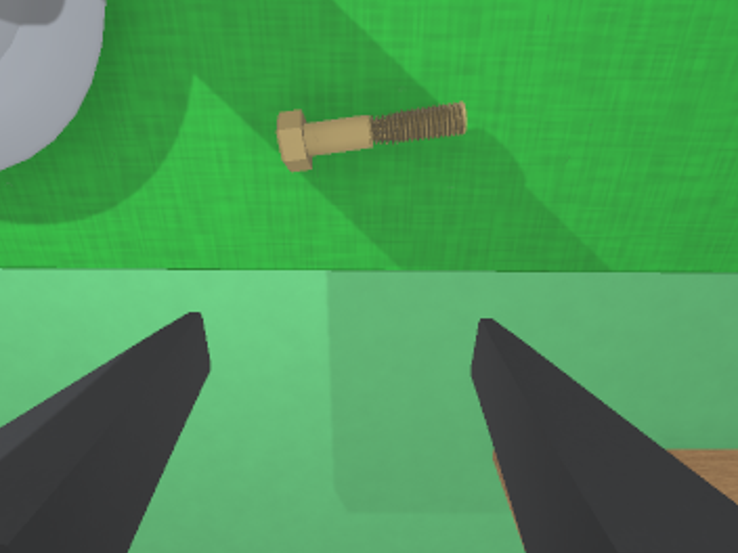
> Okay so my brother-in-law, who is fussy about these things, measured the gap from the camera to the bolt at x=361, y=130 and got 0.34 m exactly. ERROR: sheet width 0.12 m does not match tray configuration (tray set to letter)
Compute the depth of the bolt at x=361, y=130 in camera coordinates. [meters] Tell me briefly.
Based on your figure, 0.34 m.
